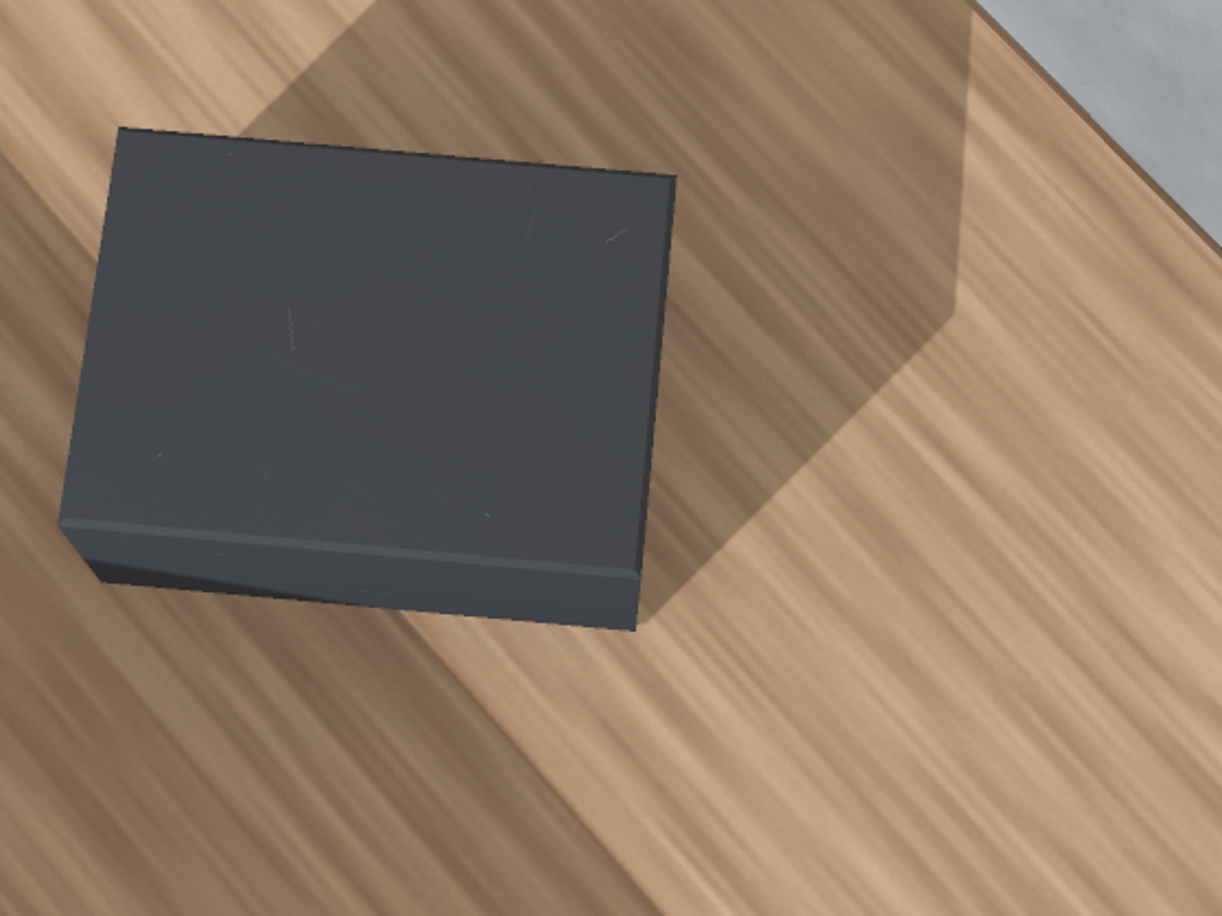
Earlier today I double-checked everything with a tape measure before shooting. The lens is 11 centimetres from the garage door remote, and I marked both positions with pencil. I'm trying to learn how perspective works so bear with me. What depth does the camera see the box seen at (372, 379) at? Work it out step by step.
Real size ≈ 6.4 cm
Edge pixels: (84, 350), (657, 403)
Size in pixels = √((657 − 84)² + (403 − 350)²) = 575 px
Focal length ≈ 2660 px
Distance from the camera = focal length × real size / size in pixels = 2660 × 6.4 / 575 = 29.6 cm
